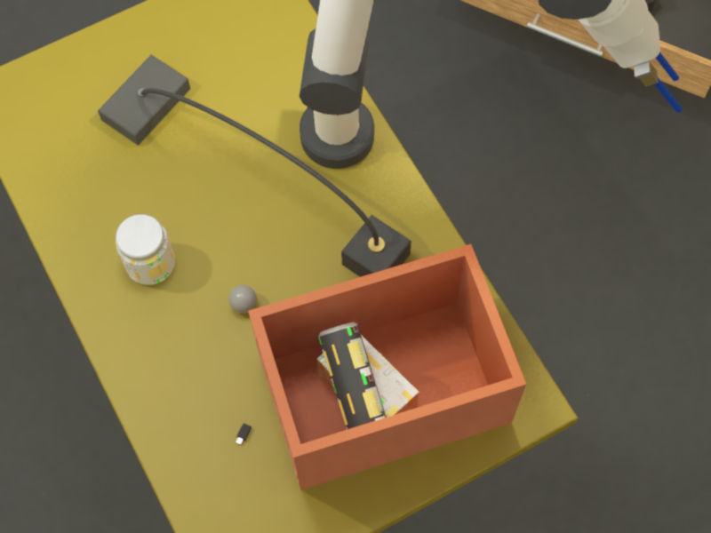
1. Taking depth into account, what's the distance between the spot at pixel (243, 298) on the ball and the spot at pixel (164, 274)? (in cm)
12 centimeters
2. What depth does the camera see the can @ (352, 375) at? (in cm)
158 centimeters
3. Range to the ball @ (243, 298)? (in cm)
174 centimeters
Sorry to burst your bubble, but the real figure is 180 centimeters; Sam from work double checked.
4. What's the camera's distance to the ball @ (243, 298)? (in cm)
180 centimeters
